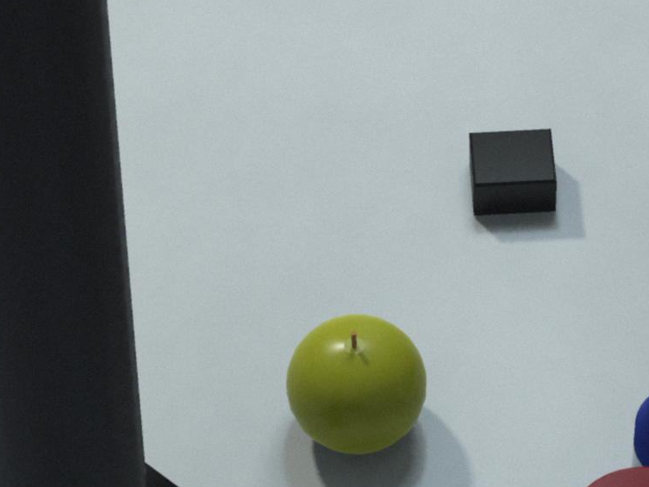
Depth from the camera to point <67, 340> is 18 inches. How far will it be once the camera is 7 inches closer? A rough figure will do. 11 inches
